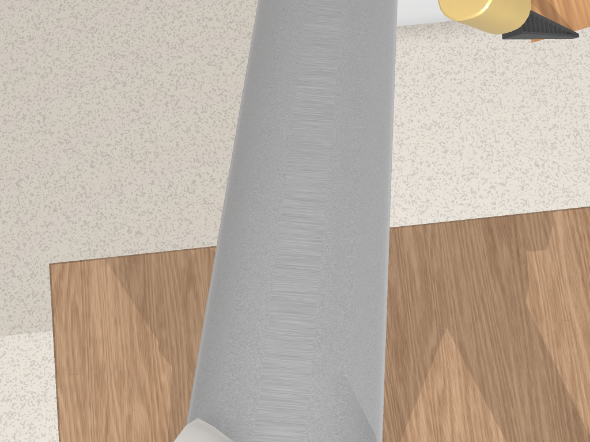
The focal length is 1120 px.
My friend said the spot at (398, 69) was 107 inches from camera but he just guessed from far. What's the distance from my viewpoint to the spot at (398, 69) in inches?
I'd estimate 81 inches.
